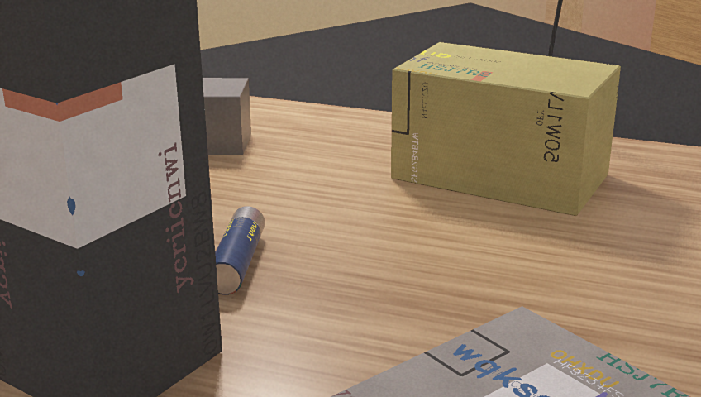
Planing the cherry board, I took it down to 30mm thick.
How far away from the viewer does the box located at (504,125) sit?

Approximately 543mm

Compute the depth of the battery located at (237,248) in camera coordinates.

Approximately 472mm

